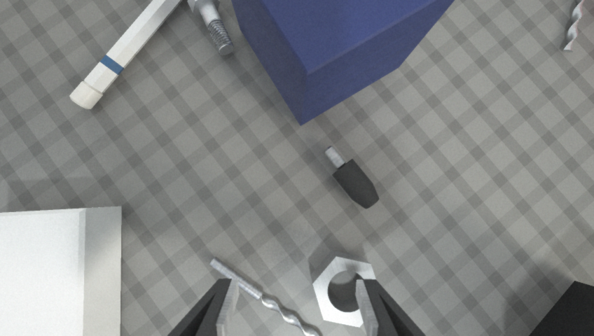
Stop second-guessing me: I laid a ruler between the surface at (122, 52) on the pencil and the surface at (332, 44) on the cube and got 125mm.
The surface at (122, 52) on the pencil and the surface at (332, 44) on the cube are 125mm apart.
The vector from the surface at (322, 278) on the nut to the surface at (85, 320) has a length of 107mm.
